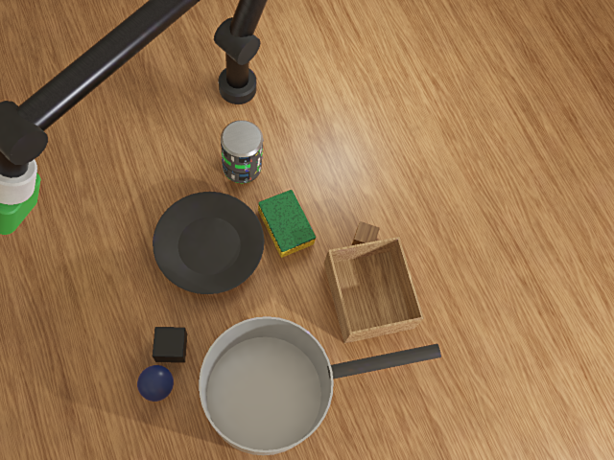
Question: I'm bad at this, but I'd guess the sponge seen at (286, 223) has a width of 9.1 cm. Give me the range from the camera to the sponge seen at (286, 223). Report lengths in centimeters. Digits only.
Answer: 116.9

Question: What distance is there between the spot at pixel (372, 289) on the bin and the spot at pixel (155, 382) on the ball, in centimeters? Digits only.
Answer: 40.3

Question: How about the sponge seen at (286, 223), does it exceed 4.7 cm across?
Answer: yes

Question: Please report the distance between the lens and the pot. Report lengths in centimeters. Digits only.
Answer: 109.1

